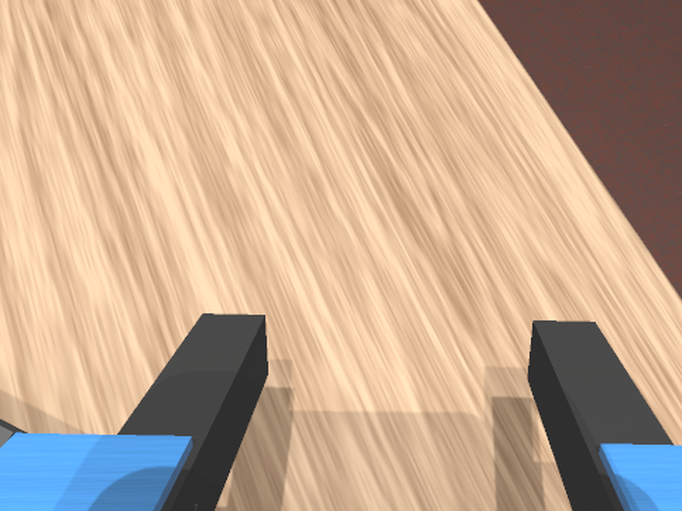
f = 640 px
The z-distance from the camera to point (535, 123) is 19.6 centimetres.
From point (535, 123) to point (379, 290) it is 7.6 centimetres.
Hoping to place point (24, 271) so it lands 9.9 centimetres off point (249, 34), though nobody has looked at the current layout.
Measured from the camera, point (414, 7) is 21.6 centimetres away.
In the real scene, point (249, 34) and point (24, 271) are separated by 9.8 centimetres, point to point.
